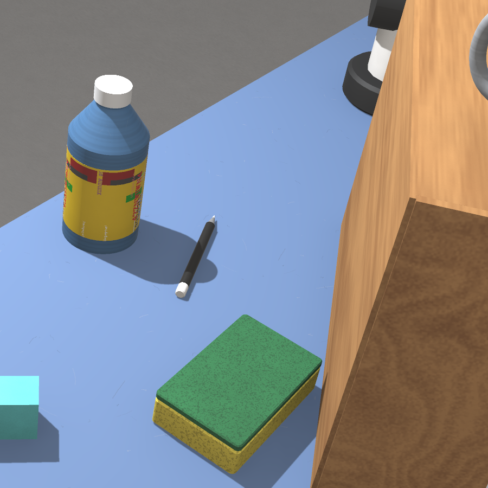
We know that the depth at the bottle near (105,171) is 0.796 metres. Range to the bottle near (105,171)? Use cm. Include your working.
Distance = 79.6 cm (your figure)
Answer: 79.6 cm
